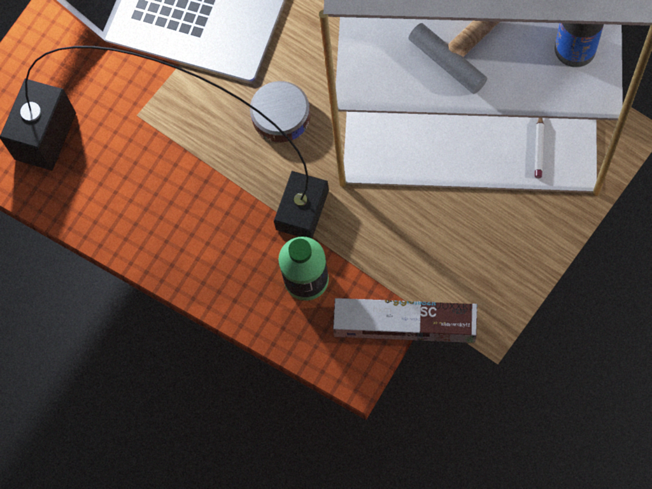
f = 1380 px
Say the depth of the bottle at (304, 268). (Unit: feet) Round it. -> ~6 feet
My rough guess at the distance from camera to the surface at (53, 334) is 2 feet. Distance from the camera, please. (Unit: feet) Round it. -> ~9 feet
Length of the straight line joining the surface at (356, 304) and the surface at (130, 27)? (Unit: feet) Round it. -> ~2 feet
